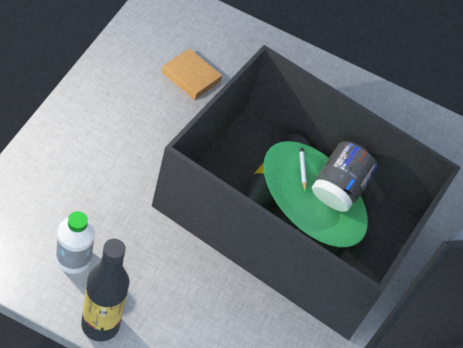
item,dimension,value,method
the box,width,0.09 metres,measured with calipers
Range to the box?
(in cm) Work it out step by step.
True size ≈ 9.0 cm (given)
Edge pixels: (173, 58), (209, 88)
Size in the image = √((209 − 173)² + (88 − 58)²) = 47 px
Focal length ≈ 900 px
Distance = focal length × true size / size in the image = 900 × 9.0 / 47 = 172.3 cm
